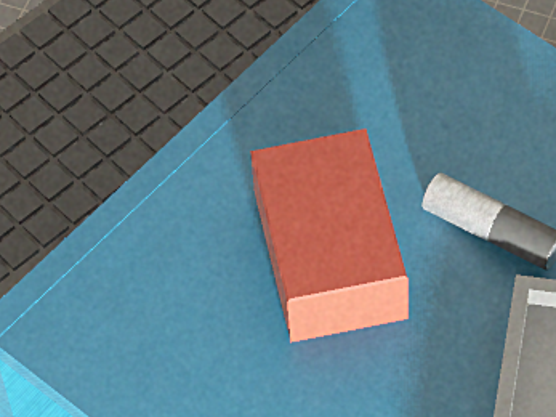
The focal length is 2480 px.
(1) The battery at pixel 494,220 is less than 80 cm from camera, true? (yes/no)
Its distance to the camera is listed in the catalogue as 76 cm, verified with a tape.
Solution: Yes
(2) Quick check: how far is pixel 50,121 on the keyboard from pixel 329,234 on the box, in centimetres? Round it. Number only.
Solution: 39
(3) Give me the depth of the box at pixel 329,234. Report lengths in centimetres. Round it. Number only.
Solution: 75
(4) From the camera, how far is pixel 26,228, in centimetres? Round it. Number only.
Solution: 108
